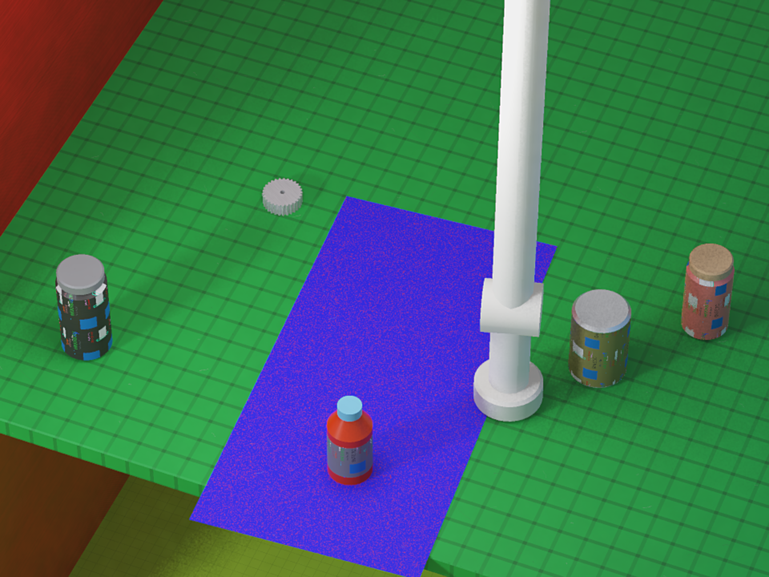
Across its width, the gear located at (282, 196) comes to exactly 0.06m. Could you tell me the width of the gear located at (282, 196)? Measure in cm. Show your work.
Real span: about 6.0 cm (from the question)
No estimate is needed, so the answer is 6.0 cm.
